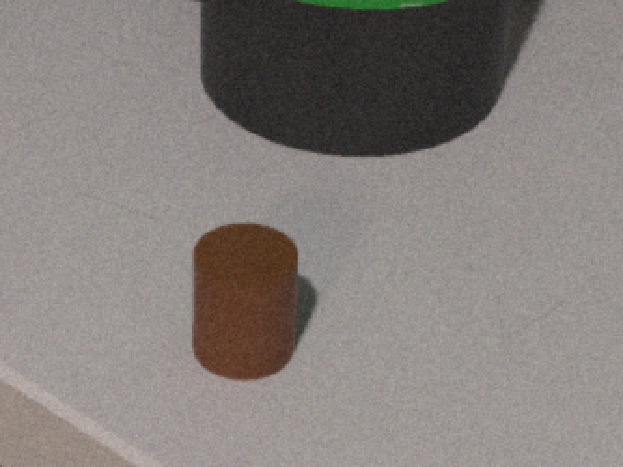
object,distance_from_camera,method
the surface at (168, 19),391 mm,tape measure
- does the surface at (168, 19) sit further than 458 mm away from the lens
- No.
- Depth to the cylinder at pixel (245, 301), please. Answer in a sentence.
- Along the camera's viewing axis, the cylinder at pixel (245, 301) is 292 mm out.
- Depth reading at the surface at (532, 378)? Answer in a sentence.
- The surface at (532, 378) is at a depth of 306 mm.
